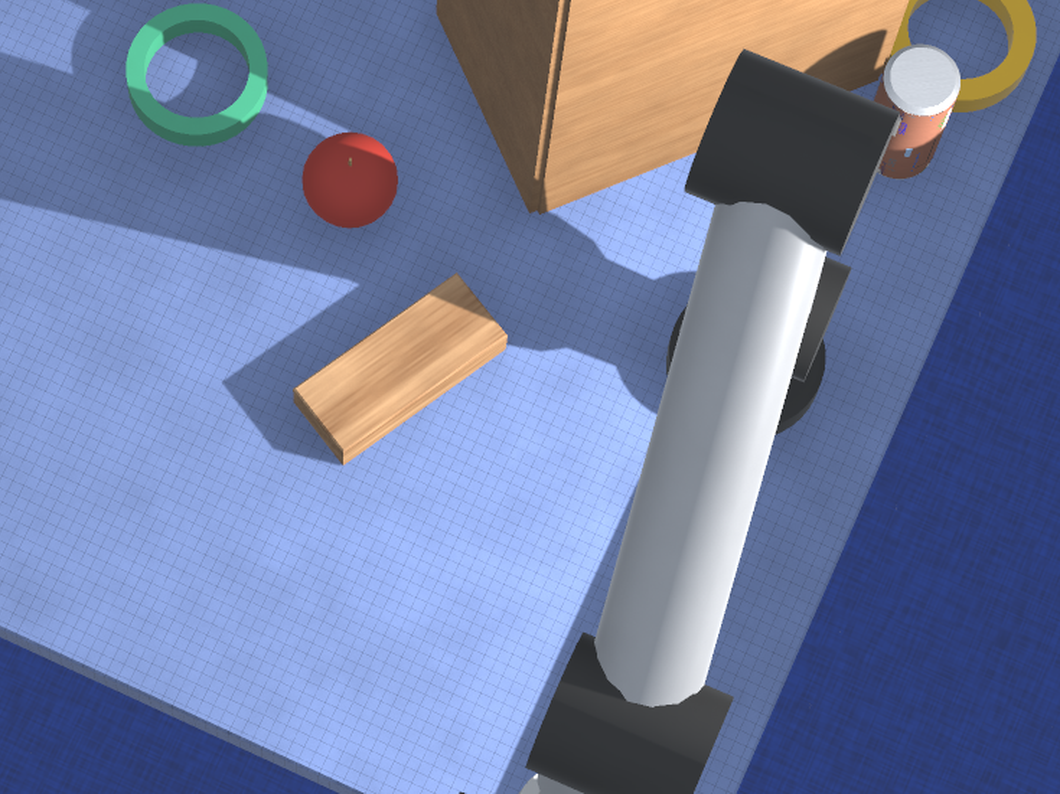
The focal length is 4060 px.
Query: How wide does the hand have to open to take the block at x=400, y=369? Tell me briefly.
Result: 0.06 m or so.
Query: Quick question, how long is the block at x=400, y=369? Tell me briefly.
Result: My estimate is 0.15 m.
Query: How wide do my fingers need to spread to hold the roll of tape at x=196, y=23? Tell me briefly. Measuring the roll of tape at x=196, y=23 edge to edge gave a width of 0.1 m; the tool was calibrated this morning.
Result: 0.1 m
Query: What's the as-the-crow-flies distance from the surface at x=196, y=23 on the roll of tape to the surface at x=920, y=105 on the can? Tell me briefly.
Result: Straight line: 0.52 m.
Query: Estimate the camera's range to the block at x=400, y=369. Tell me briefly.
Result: It's 2.79 m away.
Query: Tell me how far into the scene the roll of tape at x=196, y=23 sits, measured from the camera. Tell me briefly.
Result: 2.89 m.
